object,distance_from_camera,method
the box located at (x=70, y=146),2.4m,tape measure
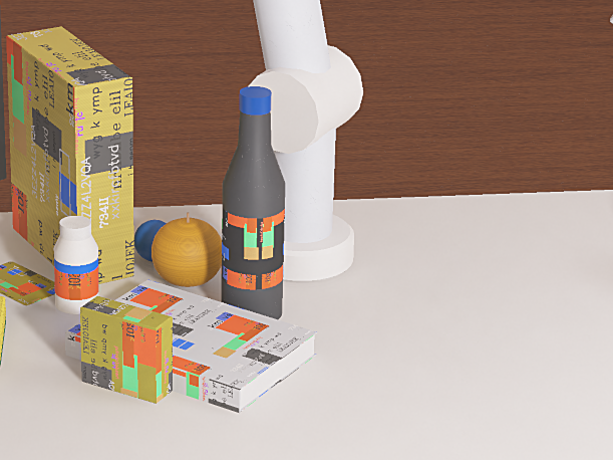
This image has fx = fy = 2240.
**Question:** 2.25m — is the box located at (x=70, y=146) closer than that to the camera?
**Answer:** nope

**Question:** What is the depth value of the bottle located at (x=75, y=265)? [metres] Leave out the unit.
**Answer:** 2.38

